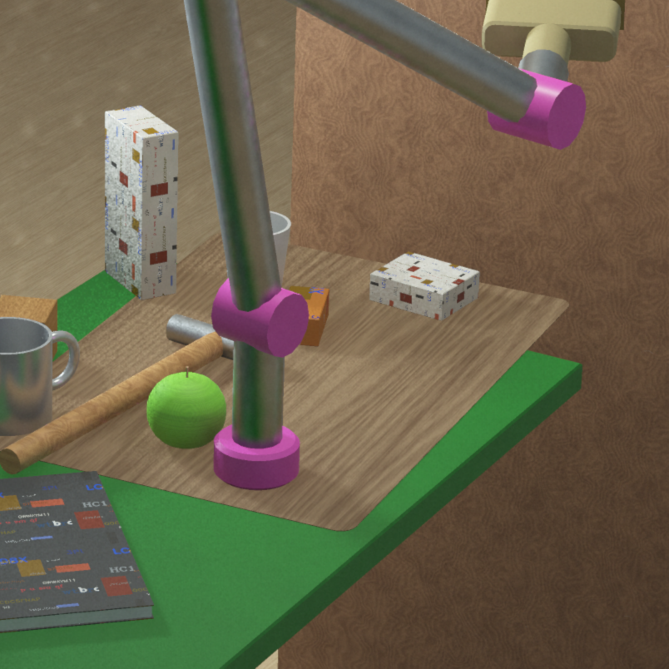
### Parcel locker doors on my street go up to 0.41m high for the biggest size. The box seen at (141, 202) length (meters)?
0.19m

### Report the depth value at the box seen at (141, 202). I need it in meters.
3.35m

